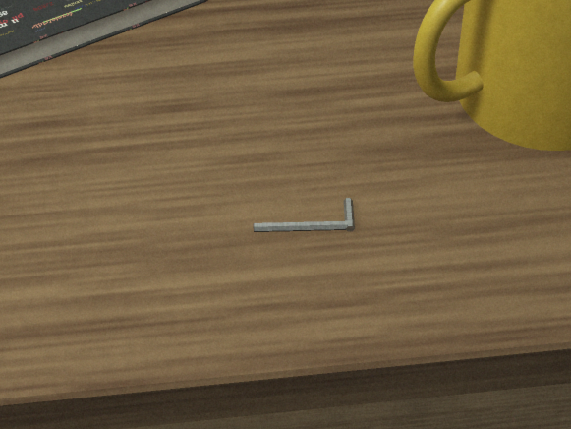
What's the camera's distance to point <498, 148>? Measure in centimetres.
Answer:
The camera is 54.8 centimetres from point <498, 148>.
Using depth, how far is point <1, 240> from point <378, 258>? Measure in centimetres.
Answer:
Roughly 16.9 centimetres.
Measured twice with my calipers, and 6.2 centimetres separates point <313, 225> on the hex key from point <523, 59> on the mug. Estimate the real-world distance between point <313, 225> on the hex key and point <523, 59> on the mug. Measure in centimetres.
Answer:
The answer is 6.2 centimetres.
